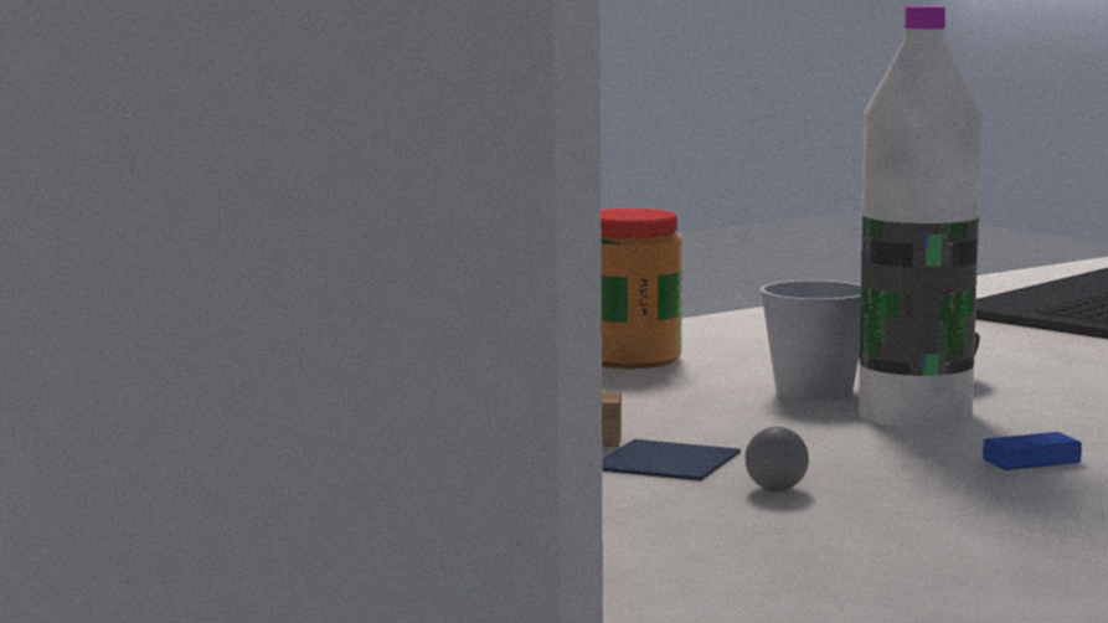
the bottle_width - 0.09m.
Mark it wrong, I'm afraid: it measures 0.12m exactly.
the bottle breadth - 0.12m.
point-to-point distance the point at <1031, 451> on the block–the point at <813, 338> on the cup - 0.34m.
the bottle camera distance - 2.09m.
